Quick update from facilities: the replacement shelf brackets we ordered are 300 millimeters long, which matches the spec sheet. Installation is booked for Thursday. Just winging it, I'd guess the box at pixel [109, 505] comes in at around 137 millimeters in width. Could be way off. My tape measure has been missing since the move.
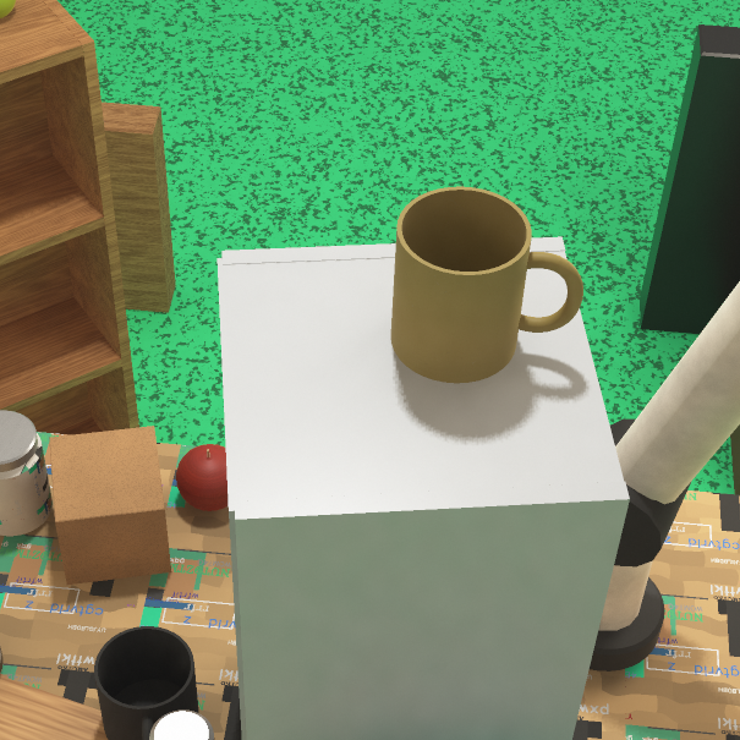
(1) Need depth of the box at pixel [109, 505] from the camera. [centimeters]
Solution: 151
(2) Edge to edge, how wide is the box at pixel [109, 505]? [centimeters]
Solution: 10.3
